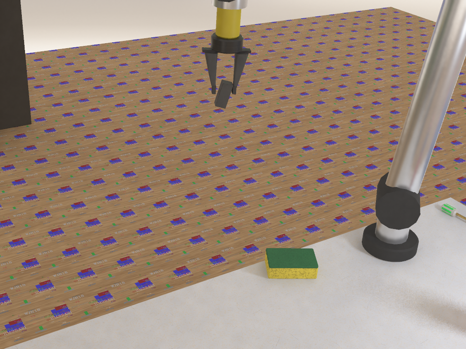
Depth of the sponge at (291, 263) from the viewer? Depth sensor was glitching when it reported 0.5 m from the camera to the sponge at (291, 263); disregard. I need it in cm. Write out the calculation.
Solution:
Actual span ≈ 11.8 cm
Edges: (265, 263), (317, 263)
Span in pixels = 317 - 265 = 52 px
Focal length ≈ 690 px
Distance = focal length · actual span / span in pixels = 690 · 11.8 / 52 = 156.6 cm
